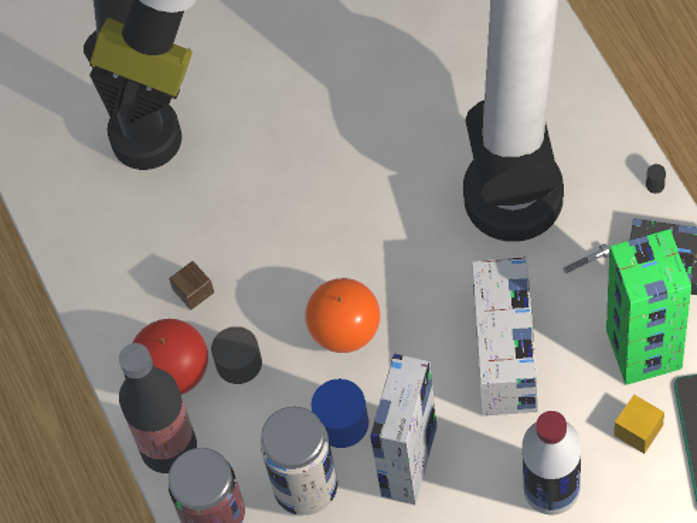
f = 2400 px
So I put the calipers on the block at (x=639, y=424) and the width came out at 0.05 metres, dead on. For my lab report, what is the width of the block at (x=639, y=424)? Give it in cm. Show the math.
Actual span = 5.0 cm (as stated)
So the width is 5.0 cm.
